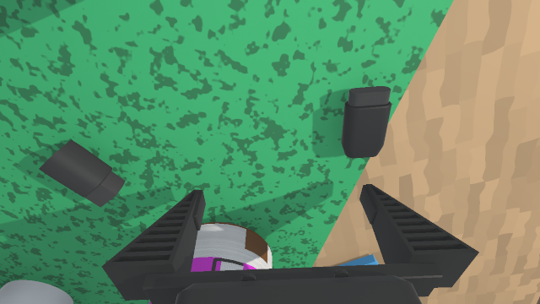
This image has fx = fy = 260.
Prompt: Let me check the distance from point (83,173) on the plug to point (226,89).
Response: About 84 millimeters.

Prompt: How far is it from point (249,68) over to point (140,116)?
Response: Somewhere around 61 millimeters.

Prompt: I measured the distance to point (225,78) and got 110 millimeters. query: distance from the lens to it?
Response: 110 millimeters from the camera.

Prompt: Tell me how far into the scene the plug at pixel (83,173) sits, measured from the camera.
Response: Depth: 120 millimeters.

